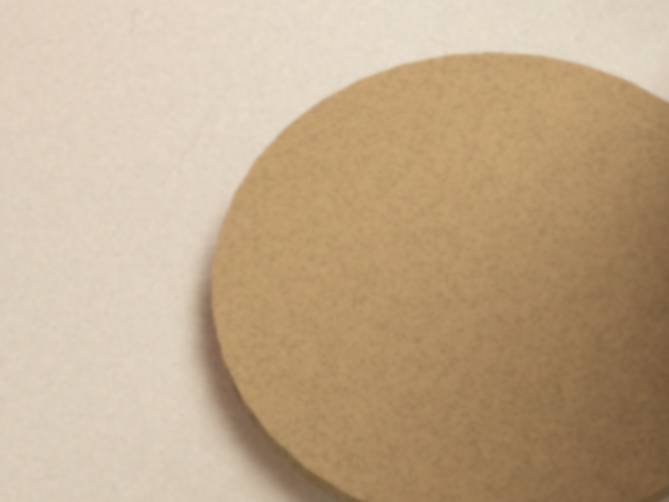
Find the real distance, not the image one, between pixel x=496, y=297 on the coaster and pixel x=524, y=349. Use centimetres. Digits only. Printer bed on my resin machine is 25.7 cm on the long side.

1

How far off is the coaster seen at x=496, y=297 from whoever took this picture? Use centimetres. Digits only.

33.9

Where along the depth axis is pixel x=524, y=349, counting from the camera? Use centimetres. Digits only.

33.4

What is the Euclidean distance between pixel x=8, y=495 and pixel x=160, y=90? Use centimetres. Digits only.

7.6

